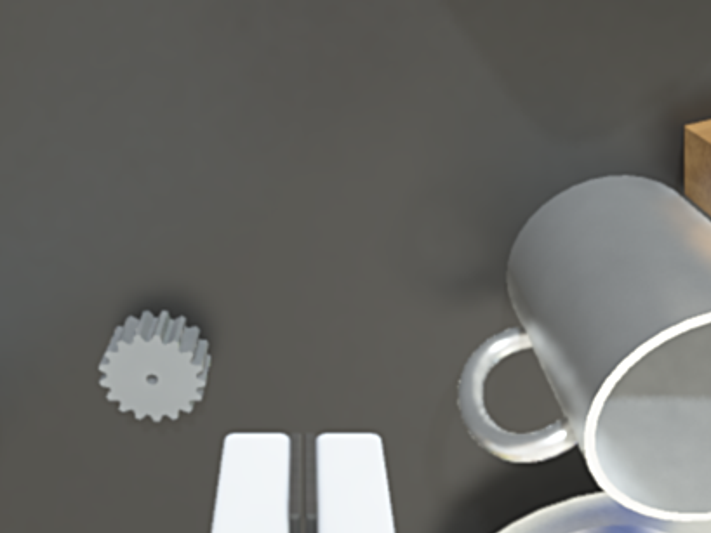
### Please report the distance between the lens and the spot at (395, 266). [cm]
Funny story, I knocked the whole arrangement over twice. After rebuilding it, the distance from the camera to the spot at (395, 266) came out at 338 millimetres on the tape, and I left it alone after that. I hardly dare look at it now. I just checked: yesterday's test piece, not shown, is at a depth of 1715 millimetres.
33.8

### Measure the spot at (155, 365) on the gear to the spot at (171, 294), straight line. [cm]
3.3

